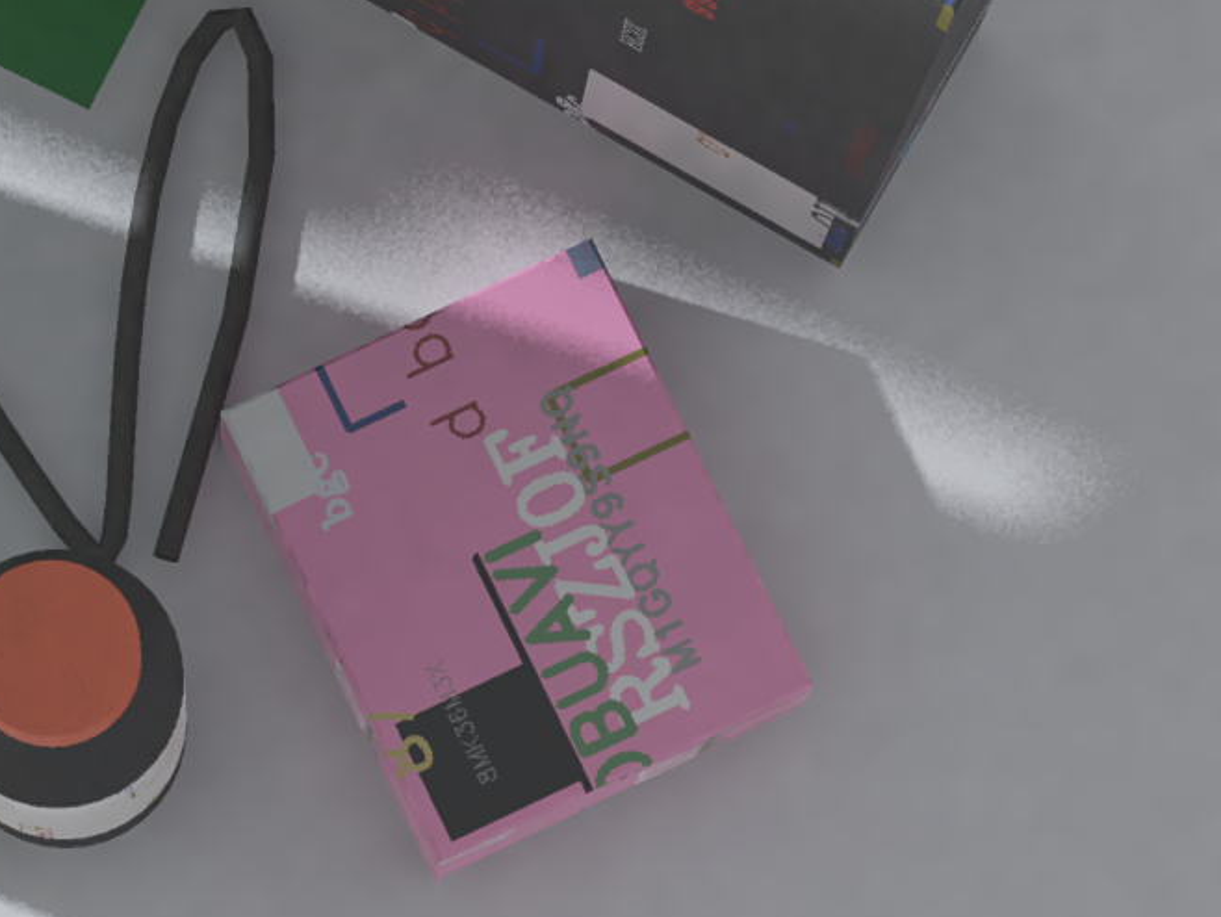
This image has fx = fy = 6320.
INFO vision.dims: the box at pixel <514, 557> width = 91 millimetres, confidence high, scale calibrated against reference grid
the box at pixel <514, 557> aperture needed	91 millimetres
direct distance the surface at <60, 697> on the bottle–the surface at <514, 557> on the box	134 millimetres
